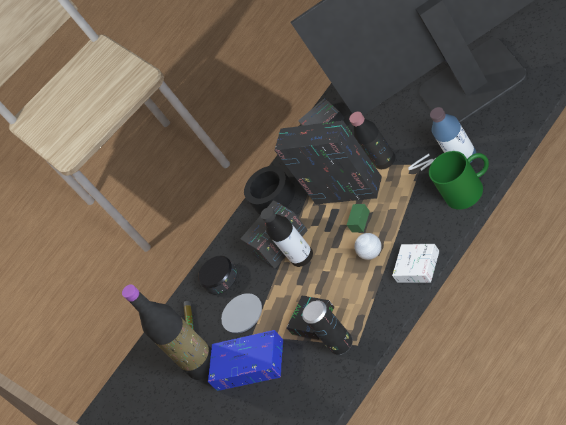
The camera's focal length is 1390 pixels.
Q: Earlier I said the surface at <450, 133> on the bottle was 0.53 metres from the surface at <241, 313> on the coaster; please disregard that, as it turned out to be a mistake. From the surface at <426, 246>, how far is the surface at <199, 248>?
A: Roughly 1.68 metres.
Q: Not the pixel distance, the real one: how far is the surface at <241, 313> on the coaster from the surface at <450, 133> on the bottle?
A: Roughly 0.6 metres.
